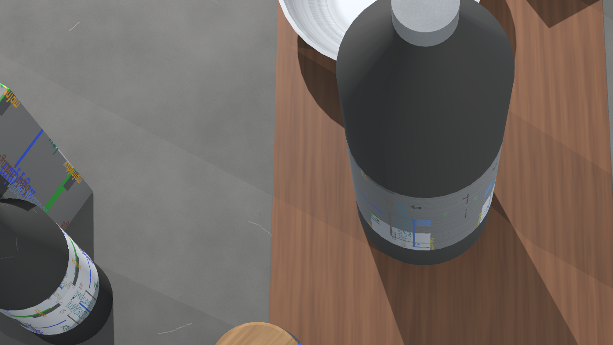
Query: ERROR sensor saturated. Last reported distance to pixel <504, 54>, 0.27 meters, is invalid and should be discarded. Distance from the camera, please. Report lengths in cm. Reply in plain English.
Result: 64 cm from the camera.
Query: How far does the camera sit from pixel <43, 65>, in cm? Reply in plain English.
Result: Depth: 92.6 cm.
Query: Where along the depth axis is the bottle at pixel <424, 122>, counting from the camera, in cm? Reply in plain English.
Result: Approximately 62.6 cm.
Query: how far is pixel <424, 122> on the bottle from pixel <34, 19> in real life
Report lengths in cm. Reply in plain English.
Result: roughly 40.8 cm
